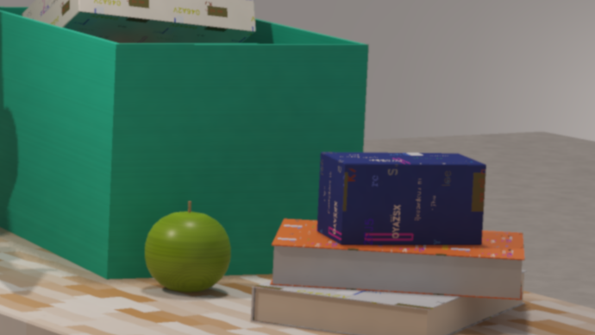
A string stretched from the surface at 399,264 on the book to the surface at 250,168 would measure 0.9ft.
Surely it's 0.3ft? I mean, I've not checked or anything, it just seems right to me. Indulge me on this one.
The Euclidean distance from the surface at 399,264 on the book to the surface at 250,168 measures 0.9ft.
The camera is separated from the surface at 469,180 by 8.3ft.
